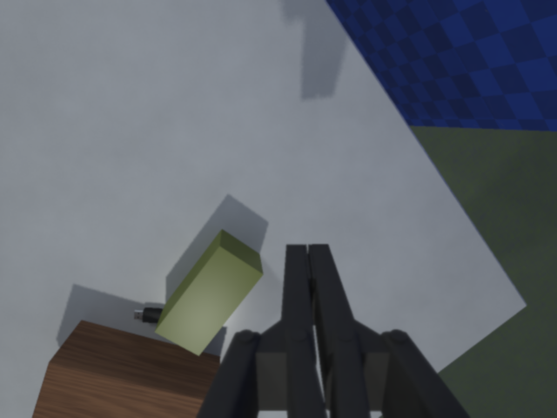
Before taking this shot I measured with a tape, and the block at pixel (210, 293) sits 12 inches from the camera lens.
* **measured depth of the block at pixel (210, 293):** 12 inches
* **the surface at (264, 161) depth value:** 13 inches
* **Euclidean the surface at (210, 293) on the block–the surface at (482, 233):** 72 inches
